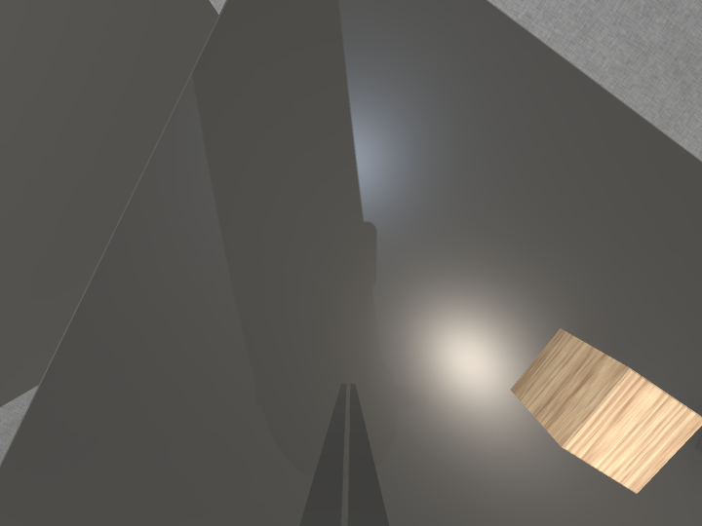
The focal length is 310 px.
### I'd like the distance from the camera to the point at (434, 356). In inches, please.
8.2 inches

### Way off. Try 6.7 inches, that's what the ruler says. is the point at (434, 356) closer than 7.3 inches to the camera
Yes

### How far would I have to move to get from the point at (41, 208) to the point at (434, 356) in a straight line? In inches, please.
16.1 inches

